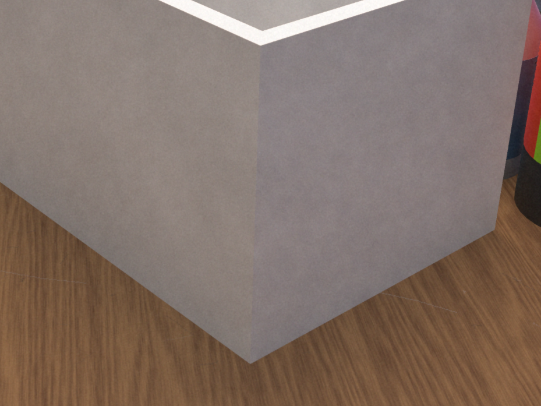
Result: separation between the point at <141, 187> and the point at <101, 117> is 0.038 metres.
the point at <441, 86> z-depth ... 0.484 metres.
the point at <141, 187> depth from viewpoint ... 0.487 metres.
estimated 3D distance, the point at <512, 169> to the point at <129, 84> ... 0.253 metres.
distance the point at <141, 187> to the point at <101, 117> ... 0.038 metres.
